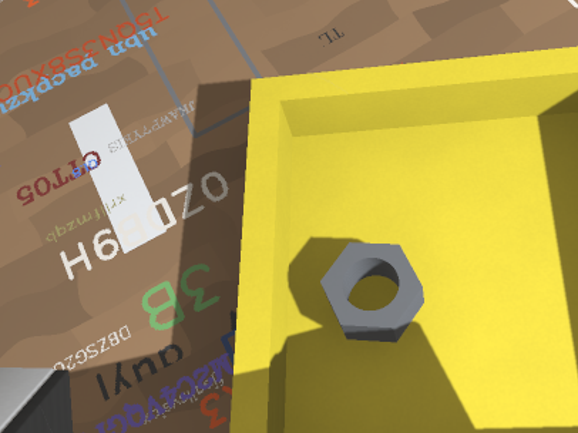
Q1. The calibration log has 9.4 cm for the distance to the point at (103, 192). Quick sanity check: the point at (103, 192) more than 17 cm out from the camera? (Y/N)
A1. N

